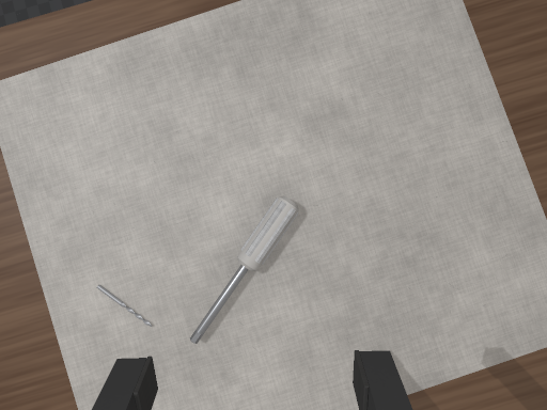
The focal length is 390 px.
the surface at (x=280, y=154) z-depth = 37 cm
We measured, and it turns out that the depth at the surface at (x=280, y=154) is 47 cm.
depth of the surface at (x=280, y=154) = 47 cm
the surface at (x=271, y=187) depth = 47 cm
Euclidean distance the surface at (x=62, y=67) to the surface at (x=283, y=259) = 36 cm
